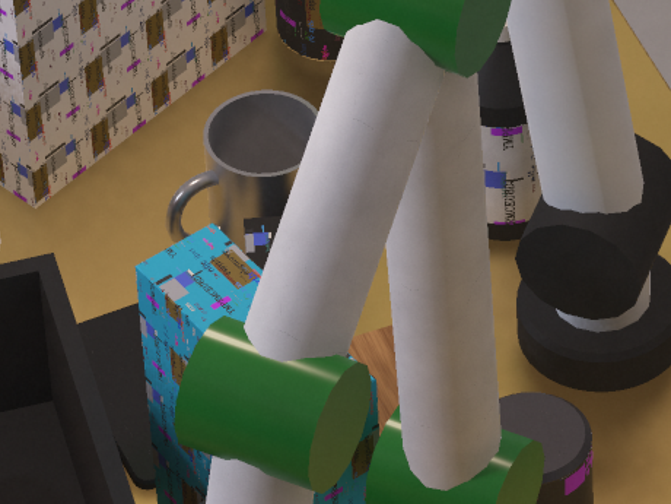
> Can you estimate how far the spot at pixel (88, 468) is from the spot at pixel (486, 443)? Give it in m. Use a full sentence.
A string stretched from the spot at pixel (486, 443) to the spot at pixel (88, 468) would measure 0.32 m.
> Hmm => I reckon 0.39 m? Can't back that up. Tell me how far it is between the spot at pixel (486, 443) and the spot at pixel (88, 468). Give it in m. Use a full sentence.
The segment joining the spot at pixel (486, 443) and the spot at pixel (88, 468) has a length of 0.32 m.
